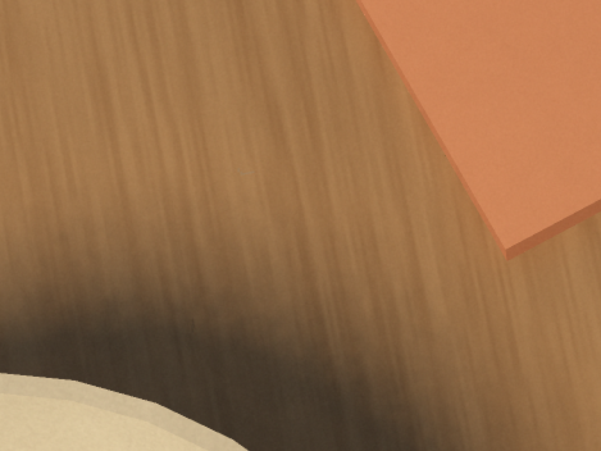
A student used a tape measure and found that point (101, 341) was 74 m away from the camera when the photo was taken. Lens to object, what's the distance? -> That 74 m doesn't fit this picture. I'd estimate 74 cm.
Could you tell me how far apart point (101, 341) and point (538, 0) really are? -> 8.6 cm.
